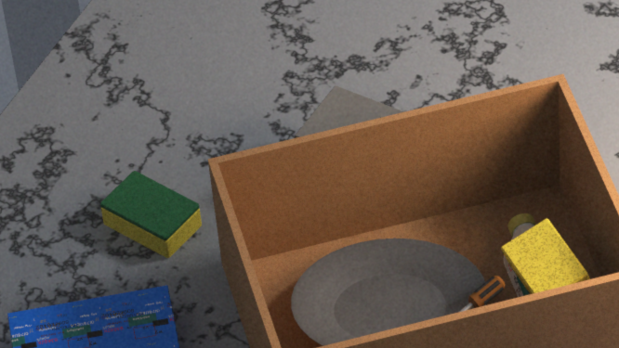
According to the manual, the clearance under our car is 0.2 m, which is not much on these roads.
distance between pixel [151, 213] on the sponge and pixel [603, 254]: 0.5 m
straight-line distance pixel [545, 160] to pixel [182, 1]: 0.5 m
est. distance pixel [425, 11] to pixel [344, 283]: 0.5 m
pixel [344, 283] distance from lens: 3.6 m
